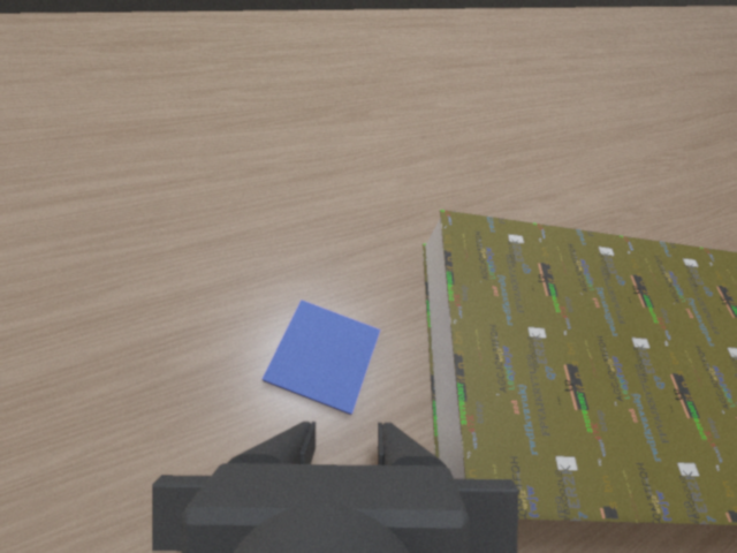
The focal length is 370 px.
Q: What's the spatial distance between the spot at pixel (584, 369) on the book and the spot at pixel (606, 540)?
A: 81 millimeters
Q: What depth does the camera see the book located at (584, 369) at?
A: 181 millimeters
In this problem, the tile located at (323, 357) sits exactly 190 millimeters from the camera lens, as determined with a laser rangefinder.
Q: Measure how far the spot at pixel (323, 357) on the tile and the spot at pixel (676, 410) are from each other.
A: 171 millimeters
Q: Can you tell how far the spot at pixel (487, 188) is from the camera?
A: 285 millimeters
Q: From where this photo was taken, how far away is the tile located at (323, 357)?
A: 190 millimeters
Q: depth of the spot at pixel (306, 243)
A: 230 millimeters
